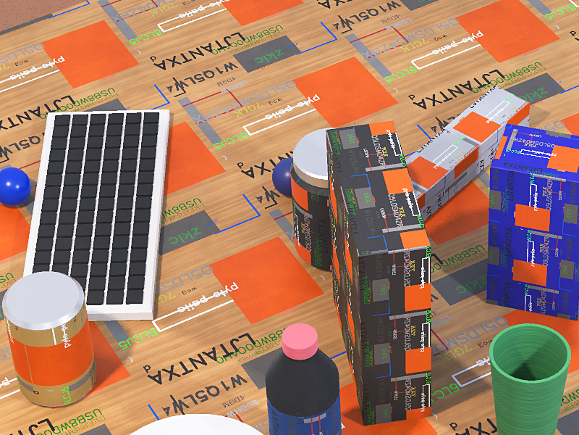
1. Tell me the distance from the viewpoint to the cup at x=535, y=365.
Approximately 1.78 m
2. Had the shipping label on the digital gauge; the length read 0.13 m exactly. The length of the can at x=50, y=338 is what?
Approximately 0.13 m
